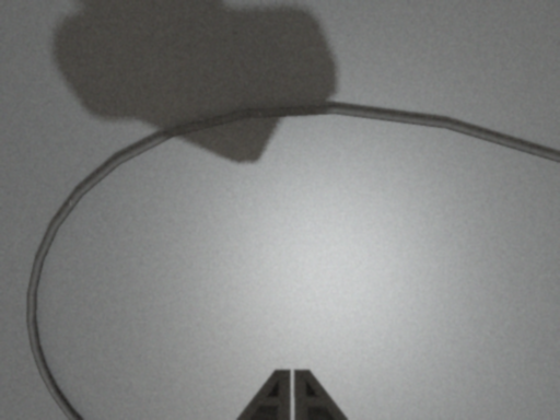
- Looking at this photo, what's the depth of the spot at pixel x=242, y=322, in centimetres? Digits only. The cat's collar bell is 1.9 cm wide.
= 24.4
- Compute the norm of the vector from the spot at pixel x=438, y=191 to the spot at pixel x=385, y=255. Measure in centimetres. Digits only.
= 4.1
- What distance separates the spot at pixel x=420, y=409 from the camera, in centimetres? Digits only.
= 26.3
